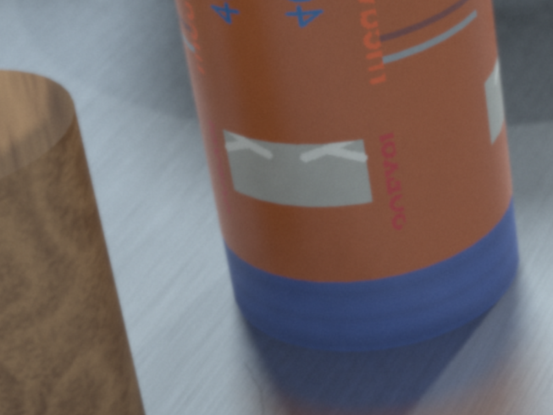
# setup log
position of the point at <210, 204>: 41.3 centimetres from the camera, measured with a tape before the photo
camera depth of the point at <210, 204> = 41.3 centimetres
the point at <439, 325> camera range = 35.9 centimetres
